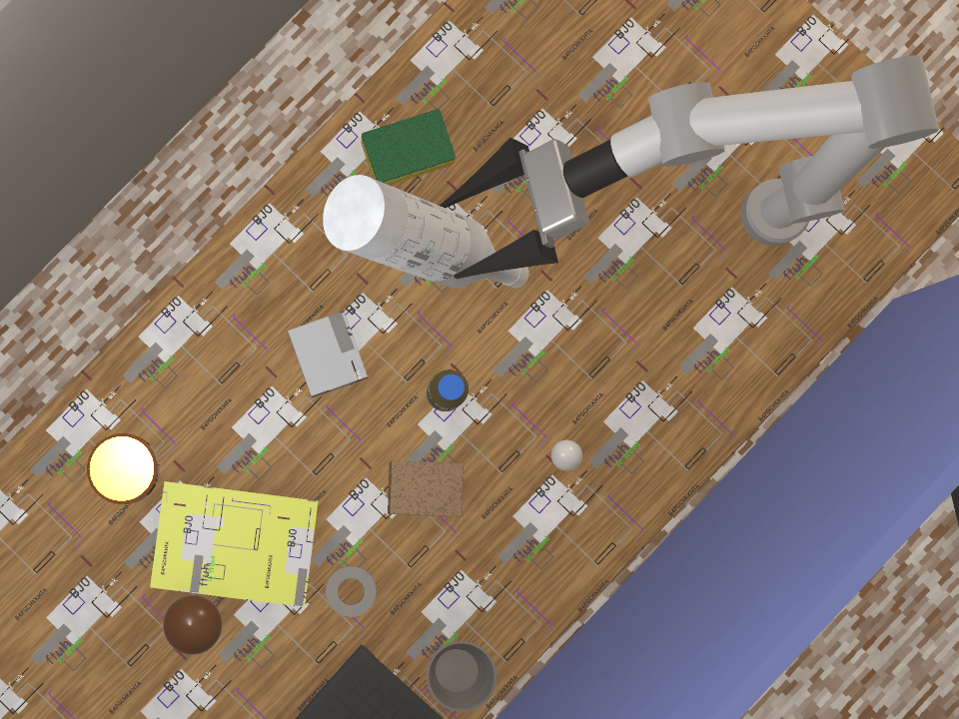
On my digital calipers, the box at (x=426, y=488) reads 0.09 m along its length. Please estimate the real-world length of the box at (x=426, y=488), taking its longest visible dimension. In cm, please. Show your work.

True span: about 9.0 cm (as stated)
Answer: 9.0 cm
